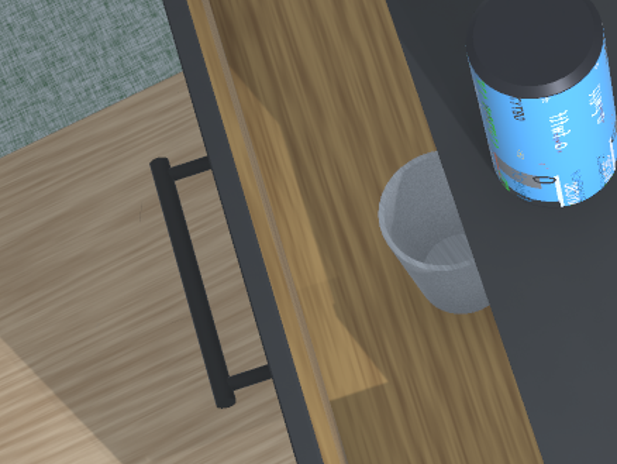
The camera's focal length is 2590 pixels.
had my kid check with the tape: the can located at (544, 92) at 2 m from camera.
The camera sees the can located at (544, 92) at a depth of 2 m.
